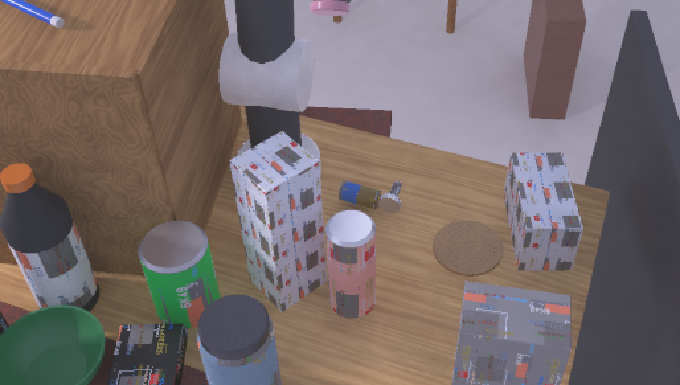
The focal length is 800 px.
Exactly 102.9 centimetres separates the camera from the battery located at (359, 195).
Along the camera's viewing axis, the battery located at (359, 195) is 102.9 centimetres out.
